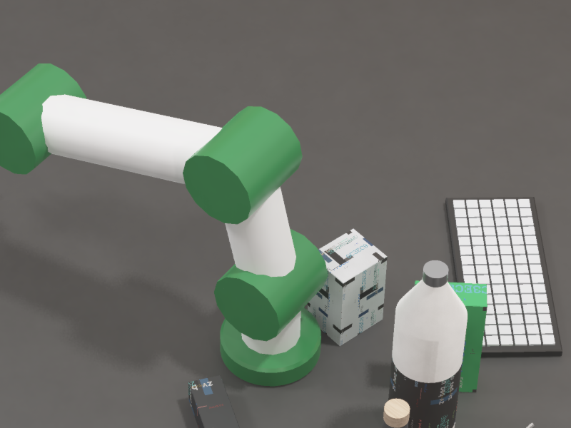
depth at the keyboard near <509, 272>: 2.7 m.
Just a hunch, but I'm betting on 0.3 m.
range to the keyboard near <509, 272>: 2.7 m.
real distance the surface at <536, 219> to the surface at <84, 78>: 0.7 m.
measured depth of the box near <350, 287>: 2.5 m.
